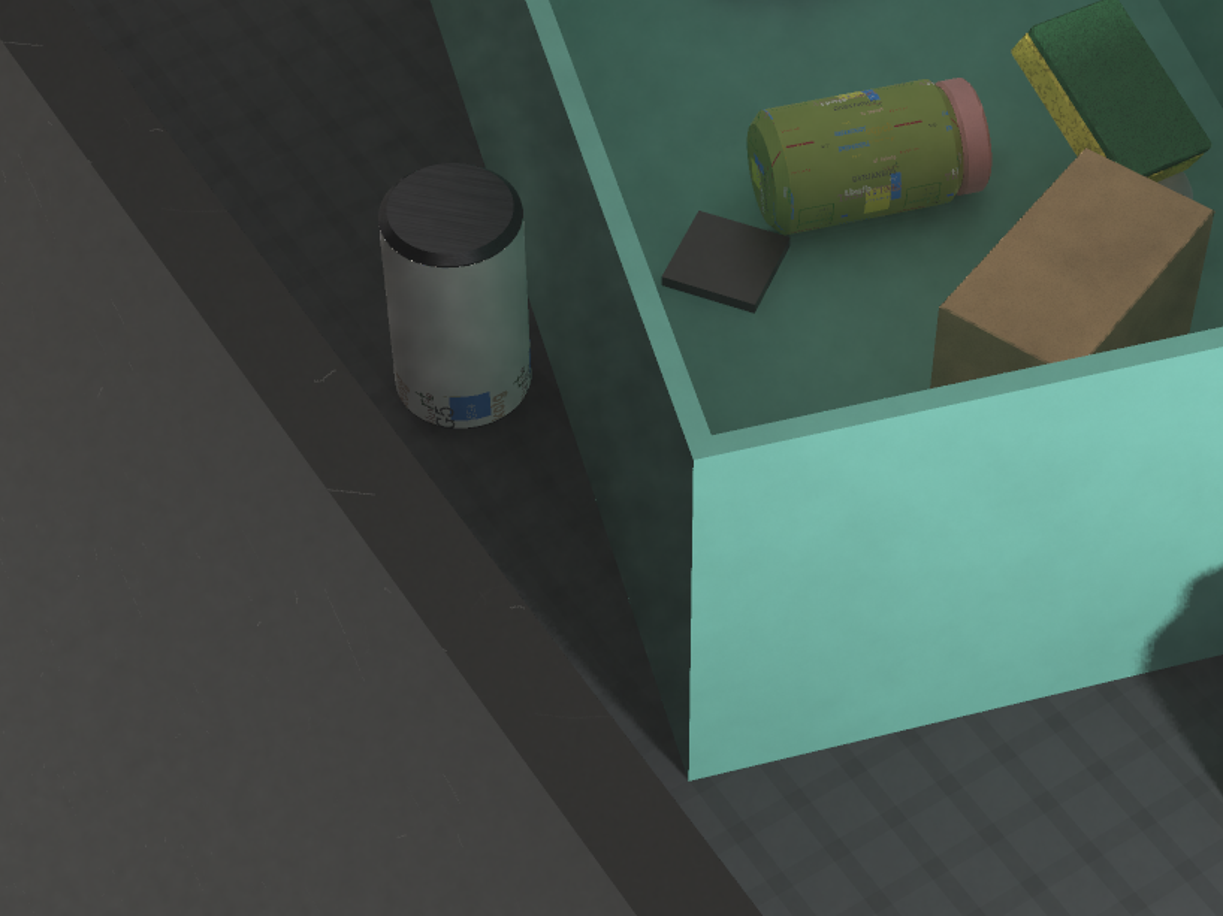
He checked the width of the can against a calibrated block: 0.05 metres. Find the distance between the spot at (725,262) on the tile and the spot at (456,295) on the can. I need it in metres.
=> 0.15
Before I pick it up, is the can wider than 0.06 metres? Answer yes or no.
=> no
